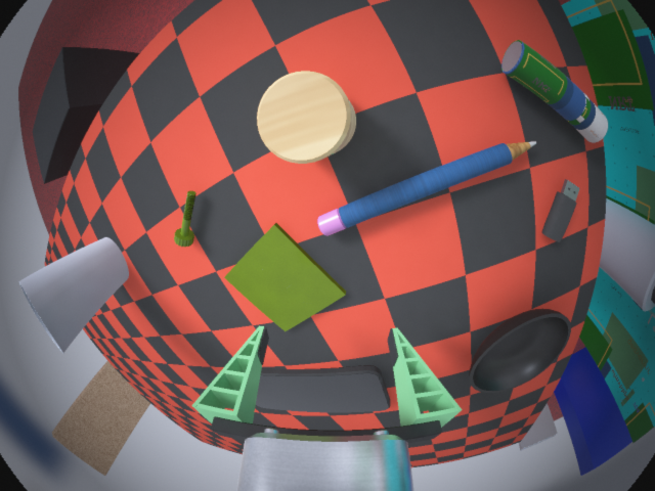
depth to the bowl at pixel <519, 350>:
5.7 inches
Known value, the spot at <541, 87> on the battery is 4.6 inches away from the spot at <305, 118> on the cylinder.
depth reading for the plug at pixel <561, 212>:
3.7 inches
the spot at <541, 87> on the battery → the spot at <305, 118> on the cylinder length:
4.6 inches
